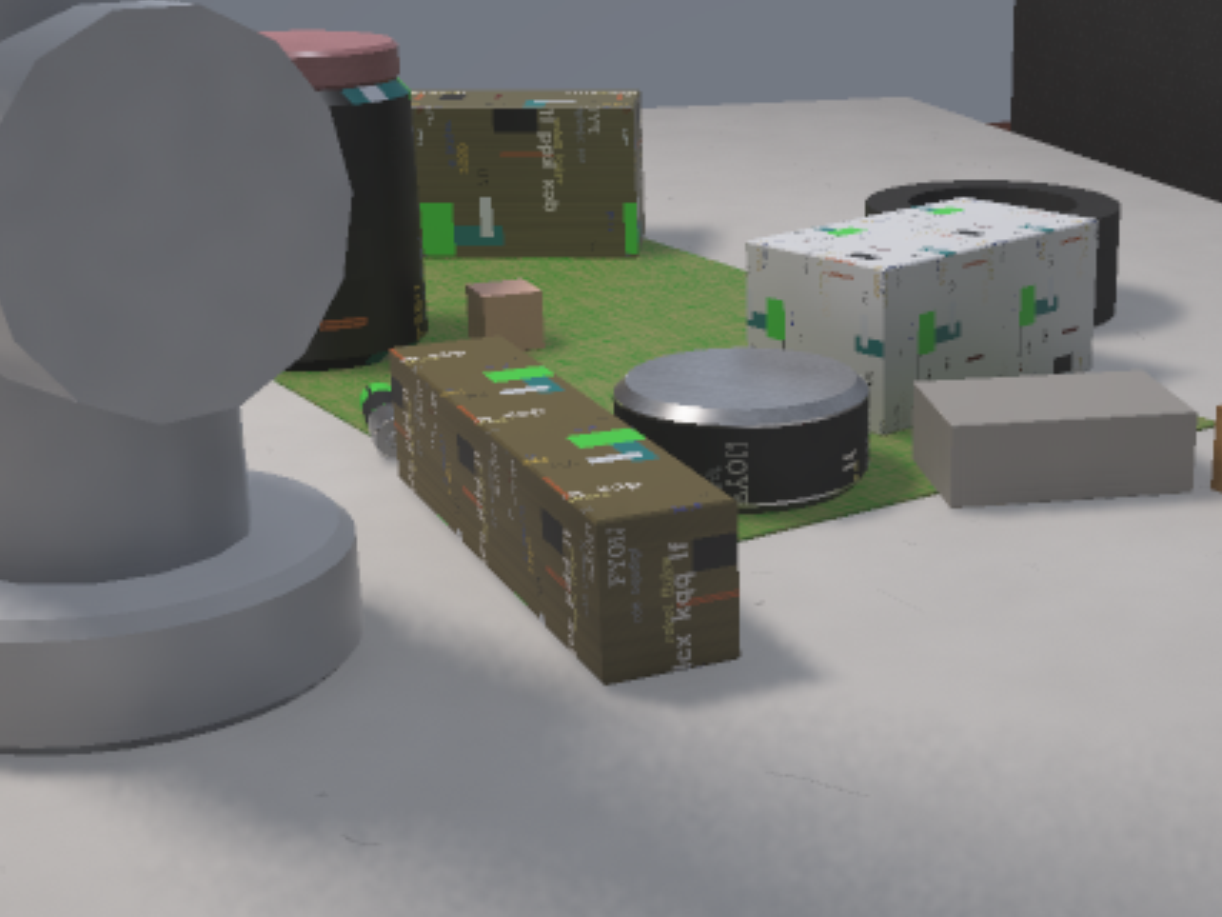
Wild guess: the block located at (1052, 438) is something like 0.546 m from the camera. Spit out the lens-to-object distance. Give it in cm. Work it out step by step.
Physical span ≈ 9.3 cm
Opposite edges: (914, 445), (1193, 431)
Apparent span = √((1193 − 914)² + (445 − 431)²) = 279 px
Focal length ≈ 1990 px
Distance from the camera = focal length × physical span ÷ apparent span = 1990 × 9.3 ÷ 279 = 66.3 cm
